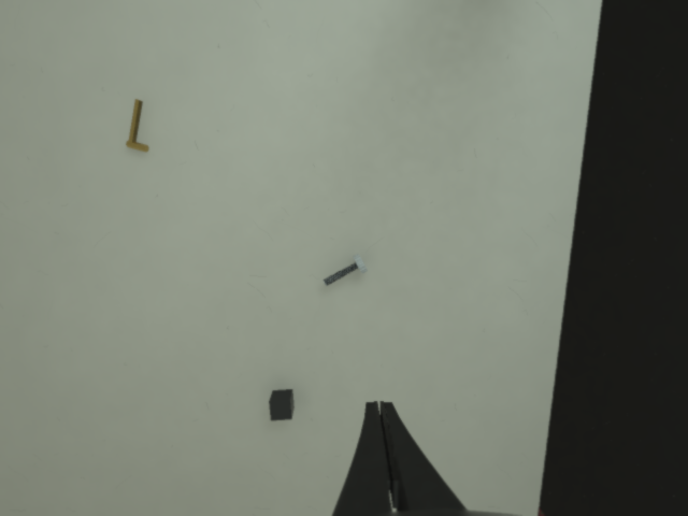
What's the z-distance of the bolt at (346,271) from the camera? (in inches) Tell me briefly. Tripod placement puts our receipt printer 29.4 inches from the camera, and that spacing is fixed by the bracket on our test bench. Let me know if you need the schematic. 15.3 inches.
